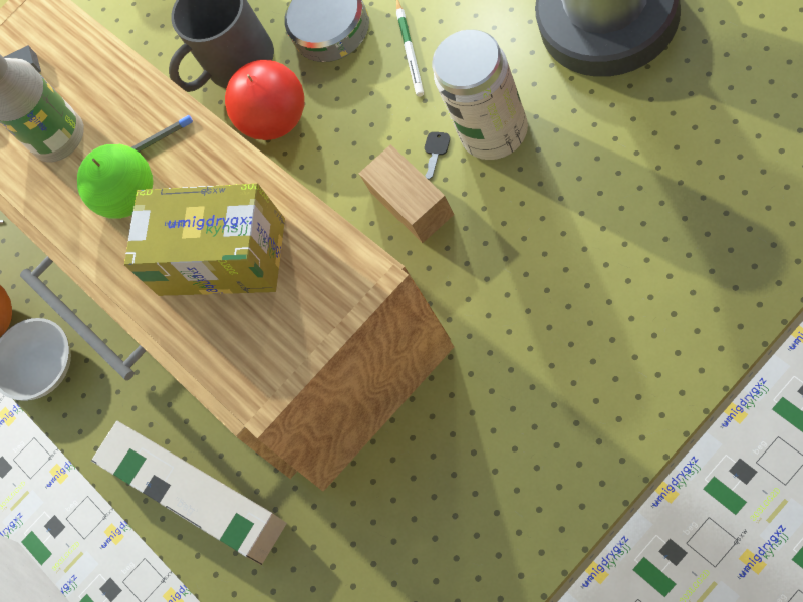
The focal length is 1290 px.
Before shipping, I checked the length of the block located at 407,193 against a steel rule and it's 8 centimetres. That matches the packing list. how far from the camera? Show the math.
True span = 8.0 cm (given)
Edges: (373, 159), (440, 226)
Span in the image = √((440 − 373)² + (226 − 159)²) = 95 px
Distance = focal length × true span ÷ span in the image = 1290 × 8.0 ÷ 95 = 108.6 cm
